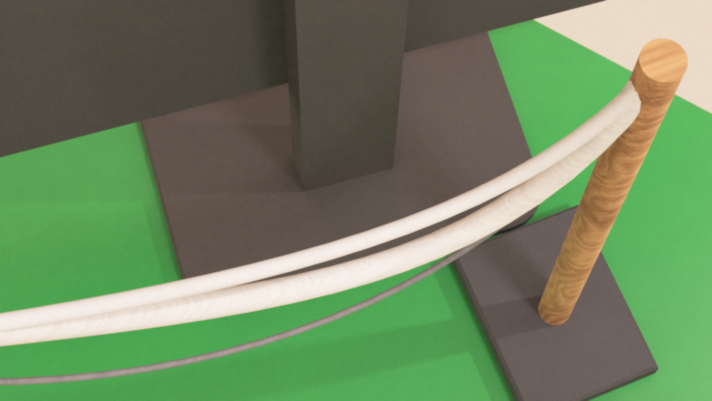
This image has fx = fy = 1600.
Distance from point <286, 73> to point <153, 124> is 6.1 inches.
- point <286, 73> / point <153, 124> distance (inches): 6.1
